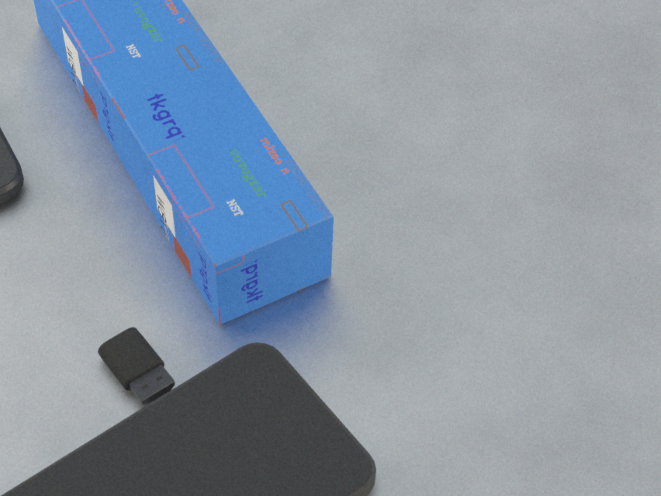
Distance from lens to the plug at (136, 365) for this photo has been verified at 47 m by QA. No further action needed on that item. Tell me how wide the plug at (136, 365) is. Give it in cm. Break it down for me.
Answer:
47 m can't be right, so I'll go by the picture.
Distance from the camera: about 48.8 cm
Opposite edges: (119, 380), (155, 352)
Size in pixels = sqrt((155 - 119)^2 + (380 - 352)^2) = 46 px
Focal length: about 1360 px
Real size = distance from the camera * size in pixels / focal length = 48.8 * 46 / 1360 = 1.7 cm
